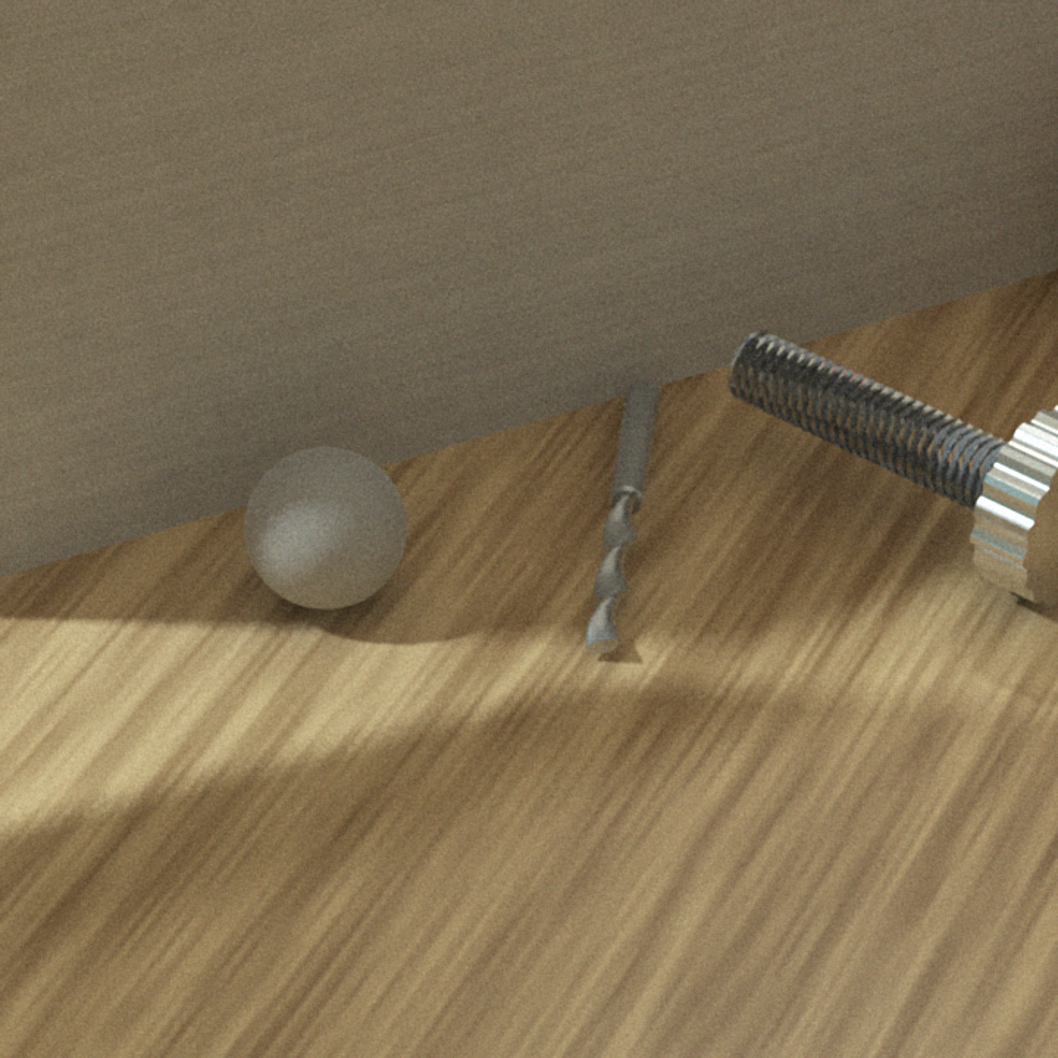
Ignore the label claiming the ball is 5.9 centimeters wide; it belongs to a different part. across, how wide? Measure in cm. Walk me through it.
Depth: about 98.8 cm
Edge pixels: (244, 528), (406, 528)
Span in pixels = 406 - 244 = 162 px
Focal length: about 5020 px
Real span = depth * span in pixels / focal length = 98.8 * 162 / 5020 = 3.2 cm
